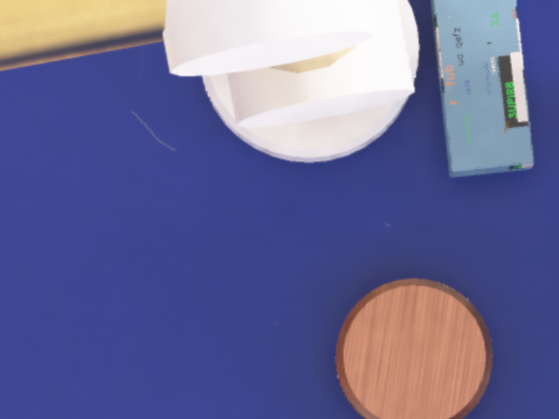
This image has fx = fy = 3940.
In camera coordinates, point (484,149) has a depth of 214 cm.
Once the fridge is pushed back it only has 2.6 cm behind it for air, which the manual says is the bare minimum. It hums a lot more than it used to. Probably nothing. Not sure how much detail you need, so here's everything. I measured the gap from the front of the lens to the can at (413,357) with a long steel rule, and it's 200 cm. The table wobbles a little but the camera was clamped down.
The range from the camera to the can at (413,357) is 200 cm.
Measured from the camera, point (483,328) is 200 cm away.
